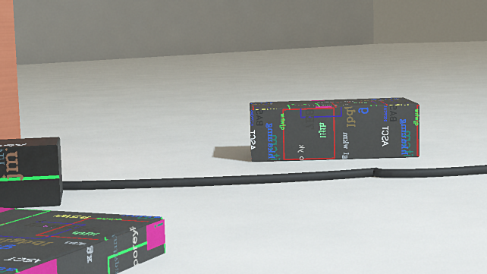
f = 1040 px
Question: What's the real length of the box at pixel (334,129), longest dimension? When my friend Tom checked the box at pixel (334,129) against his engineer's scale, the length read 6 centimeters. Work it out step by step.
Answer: Real size = 6.0 cm (as stated)
No estimate is needed, so the answer is 6.0 cm.
